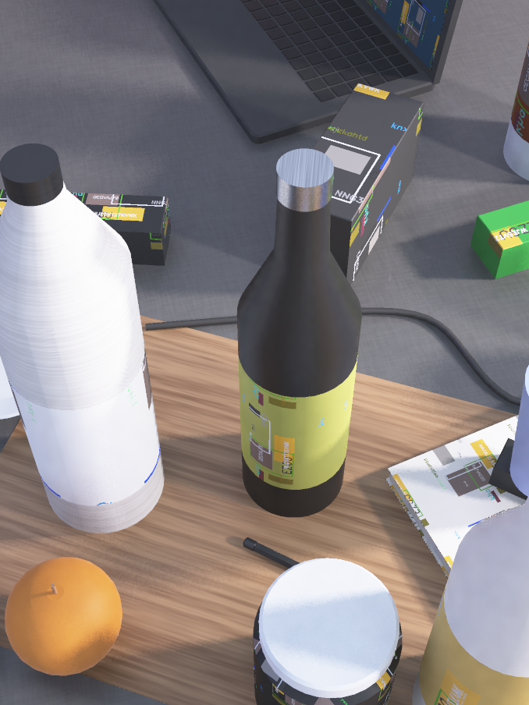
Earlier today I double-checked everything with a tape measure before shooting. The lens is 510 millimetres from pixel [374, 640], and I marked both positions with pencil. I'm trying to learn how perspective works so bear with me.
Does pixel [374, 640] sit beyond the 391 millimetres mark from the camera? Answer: yes
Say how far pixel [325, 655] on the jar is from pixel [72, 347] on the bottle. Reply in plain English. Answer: Straight line: 199 millimetres.
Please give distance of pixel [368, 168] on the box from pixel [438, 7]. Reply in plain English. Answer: It comes to 228 millimetres.
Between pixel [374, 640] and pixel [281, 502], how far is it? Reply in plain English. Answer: Straight line: 157 millimetres.
